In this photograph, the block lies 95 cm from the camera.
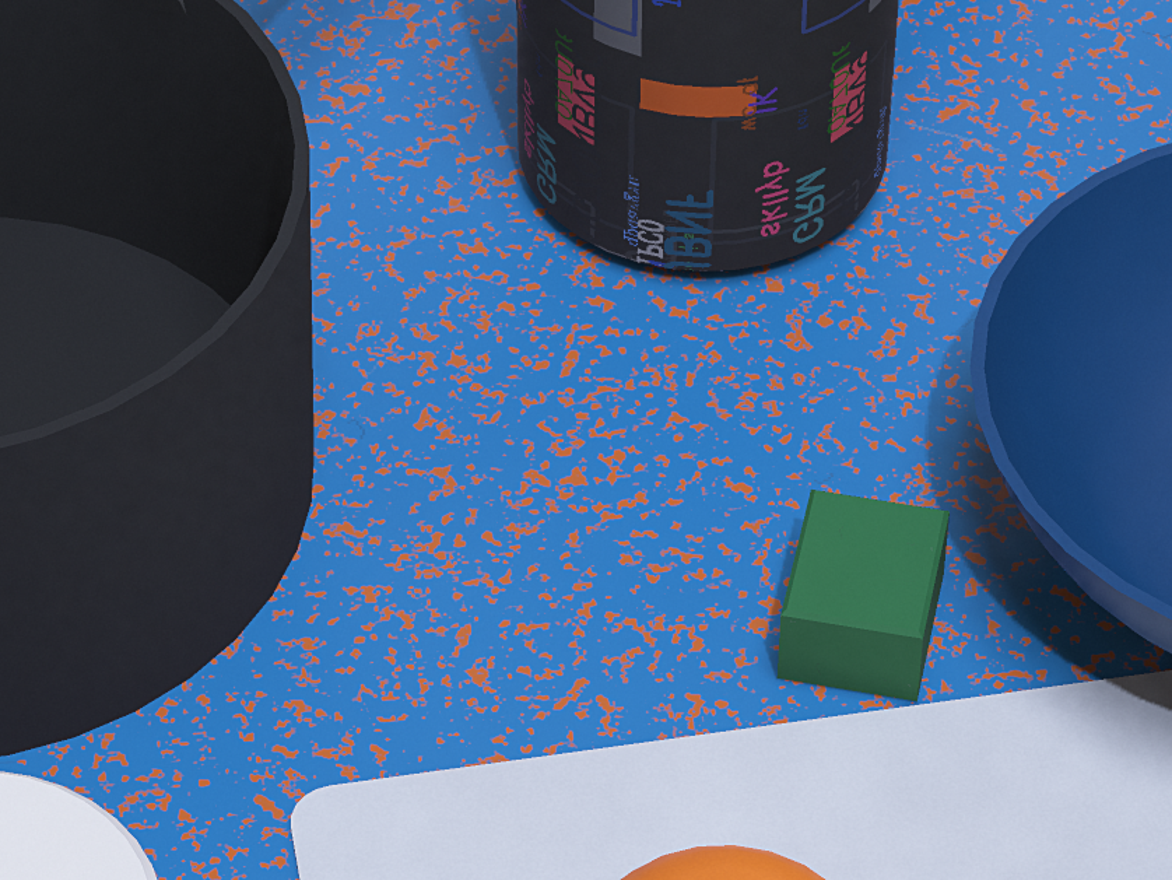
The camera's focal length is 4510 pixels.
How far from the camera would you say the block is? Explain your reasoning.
Distance from the camera = 95.0 cm (your figure)
No estimate is needed, so the answer is 95.0 cm.
